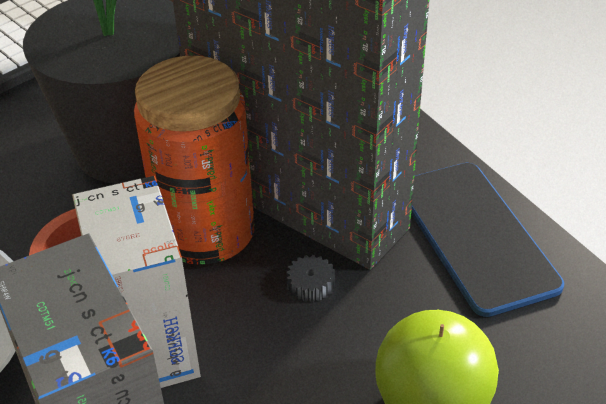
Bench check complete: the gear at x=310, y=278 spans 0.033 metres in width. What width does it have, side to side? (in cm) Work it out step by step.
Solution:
Real span = 3.3 cm (from the question)
No estimate is needed, so the answer is 3.3 cm.
